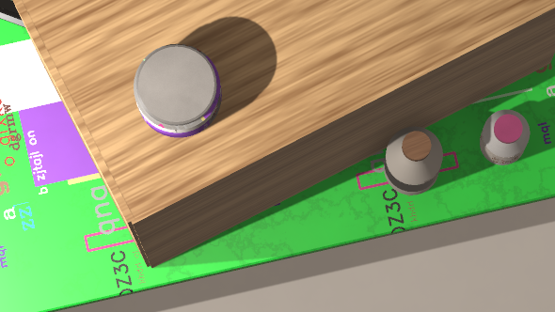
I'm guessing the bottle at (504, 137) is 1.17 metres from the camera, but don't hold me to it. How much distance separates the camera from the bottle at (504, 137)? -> 4.73 metres
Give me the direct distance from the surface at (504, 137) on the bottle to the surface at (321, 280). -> 1.09 metres
